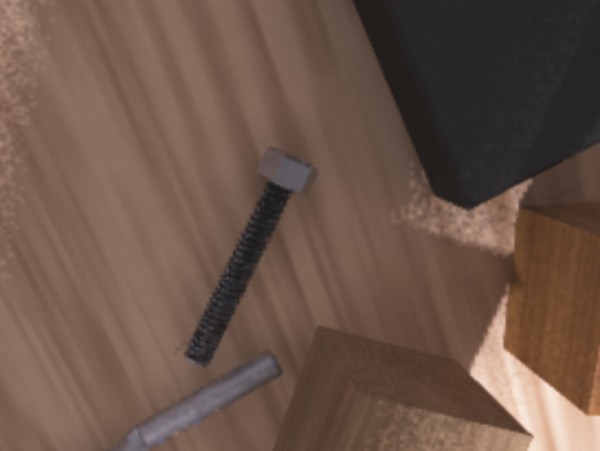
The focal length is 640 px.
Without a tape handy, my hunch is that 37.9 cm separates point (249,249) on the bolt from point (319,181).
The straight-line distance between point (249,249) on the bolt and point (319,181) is 2 cm.
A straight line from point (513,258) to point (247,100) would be 6.3 cm long.
